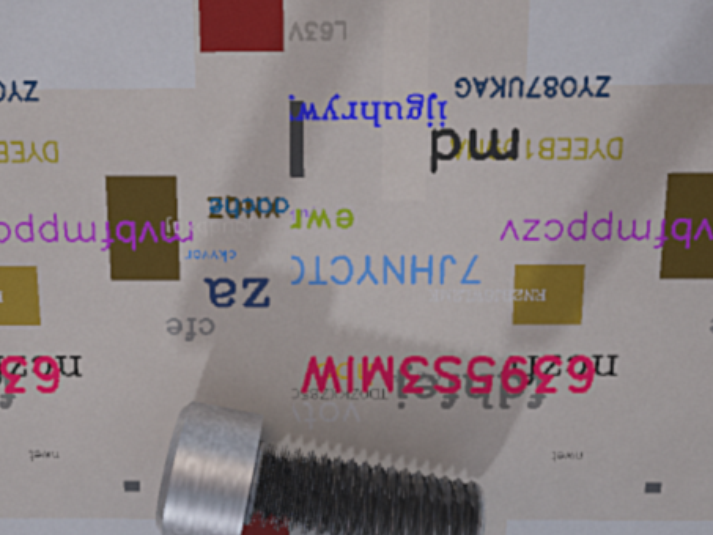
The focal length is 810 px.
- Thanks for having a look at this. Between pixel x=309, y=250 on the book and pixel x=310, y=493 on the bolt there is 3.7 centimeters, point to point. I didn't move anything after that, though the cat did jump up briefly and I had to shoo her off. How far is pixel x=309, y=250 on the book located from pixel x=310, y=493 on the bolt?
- 3.7 centimeters
